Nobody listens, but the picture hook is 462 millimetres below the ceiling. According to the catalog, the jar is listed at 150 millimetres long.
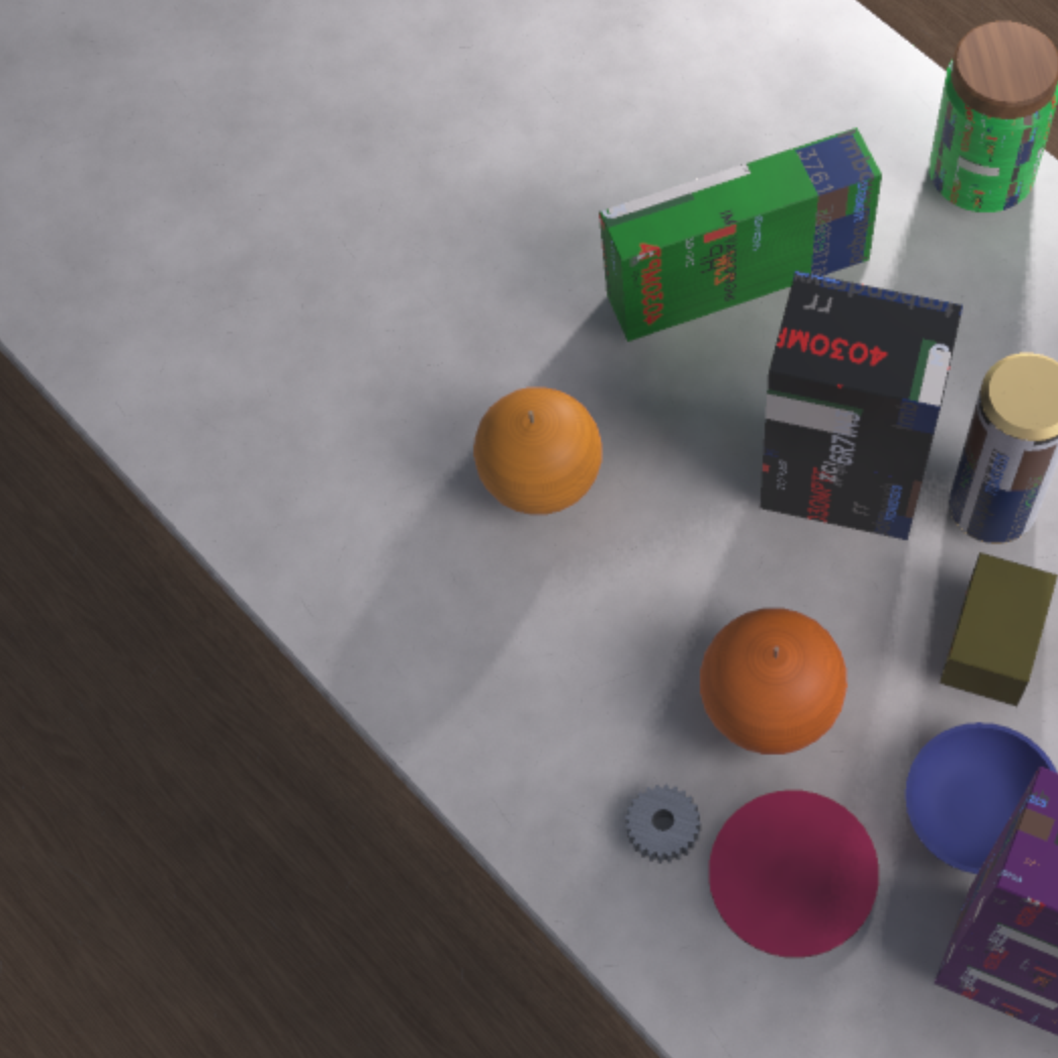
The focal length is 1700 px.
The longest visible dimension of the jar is 150 millimetres.
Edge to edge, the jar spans 88 millimetres.
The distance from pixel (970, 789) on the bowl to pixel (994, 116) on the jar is 526 millimetres.
